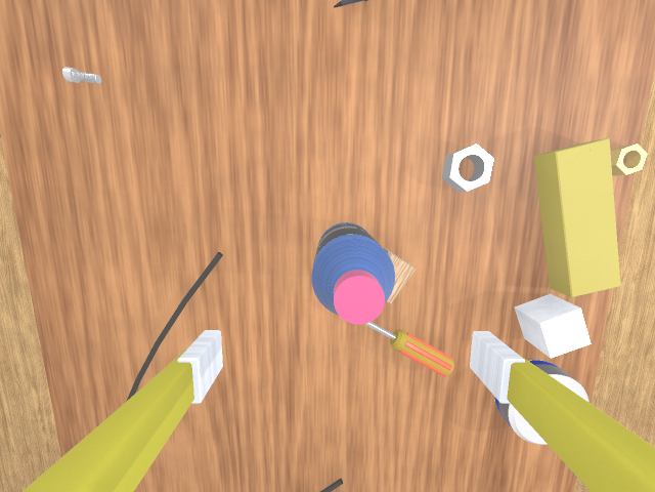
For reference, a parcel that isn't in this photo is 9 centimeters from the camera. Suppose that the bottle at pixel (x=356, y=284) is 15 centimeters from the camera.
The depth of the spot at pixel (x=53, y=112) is 26 centimeters.
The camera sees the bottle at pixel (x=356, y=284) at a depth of 15 centimeters.
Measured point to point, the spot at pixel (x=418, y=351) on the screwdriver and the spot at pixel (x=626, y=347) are 139 centimeters apart.
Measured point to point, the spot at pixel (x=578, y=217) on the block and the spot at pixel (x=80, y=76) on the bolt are 44 centimeters apart.
